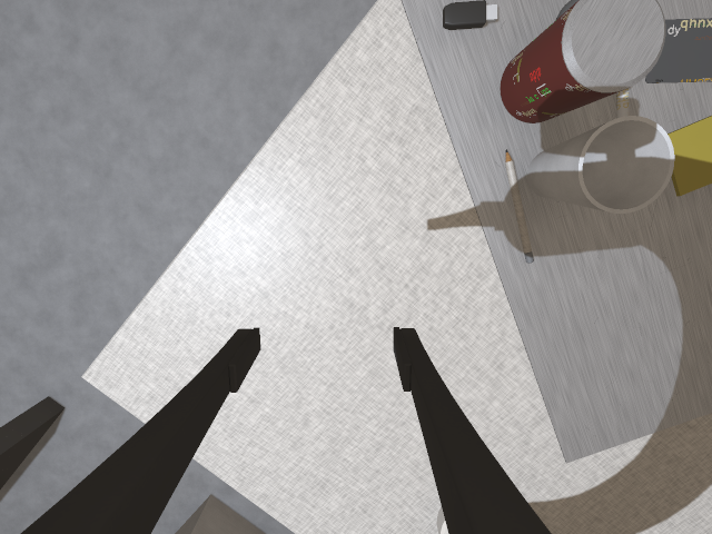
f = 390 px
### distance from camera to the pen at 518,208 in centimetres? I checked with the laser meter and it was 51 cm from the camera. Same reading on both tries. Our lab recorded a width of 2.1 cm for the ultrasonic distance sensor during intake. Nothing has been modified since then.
That's 51 cm.

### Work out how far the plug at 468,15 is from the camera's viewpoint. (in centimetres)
The camera is 46.3 cm from the plug at 468,15.

